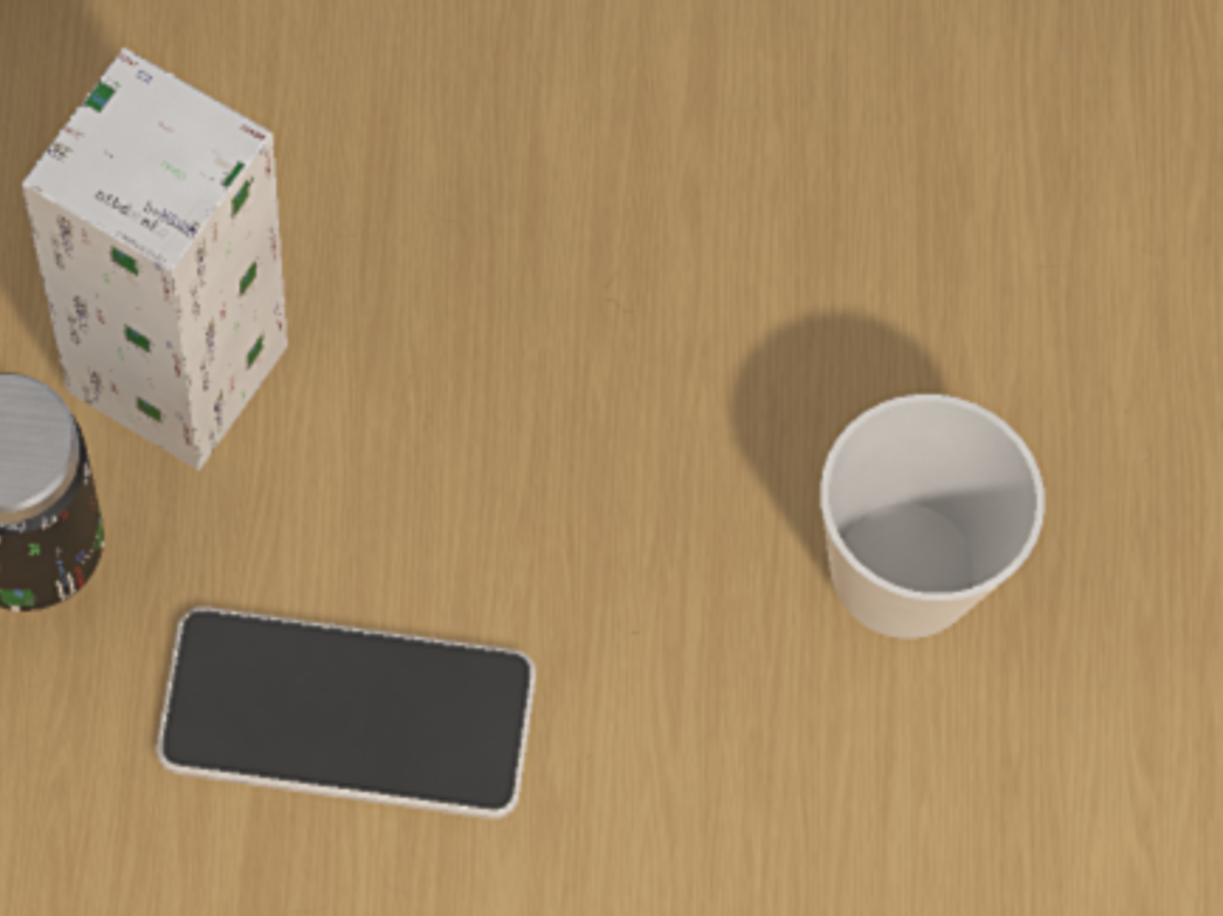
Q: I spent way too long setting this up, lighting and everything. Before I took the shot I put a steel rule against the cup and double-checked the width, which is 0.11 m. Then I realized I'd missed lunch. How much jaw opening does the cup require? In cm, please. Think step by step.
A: Actual size = 11.0 cm, as given
So the width is 11.0 cm.
